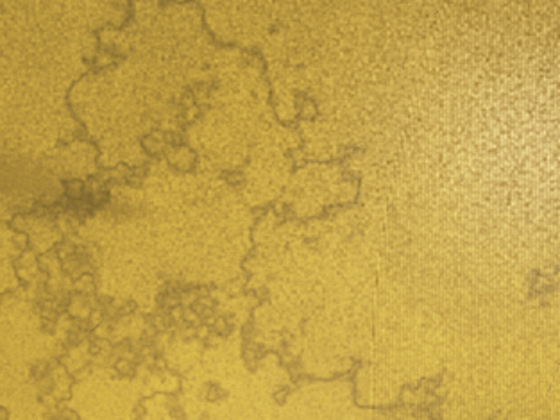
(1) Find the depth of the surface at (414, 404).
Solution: 8.2 inches
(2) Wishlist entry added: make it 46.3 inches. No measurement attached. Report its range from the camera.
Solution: 8.2 inches
